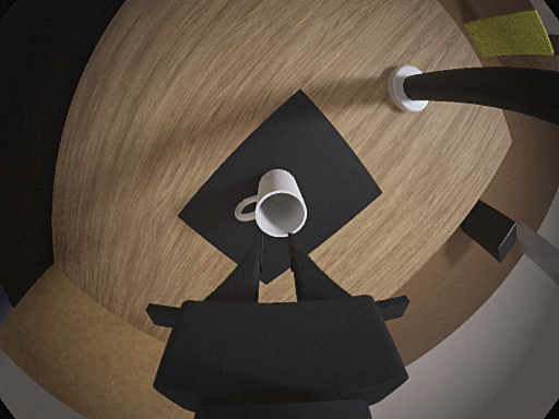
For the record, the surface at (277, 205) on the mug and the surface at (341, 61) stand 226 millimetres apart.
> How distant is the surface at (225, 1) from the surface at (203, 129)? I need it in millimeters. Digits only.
195
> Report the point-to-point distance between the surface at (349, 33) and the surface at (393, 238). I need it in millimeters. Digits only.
352
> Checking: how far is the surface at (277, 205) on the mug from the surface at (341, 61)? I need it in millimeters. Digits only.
226
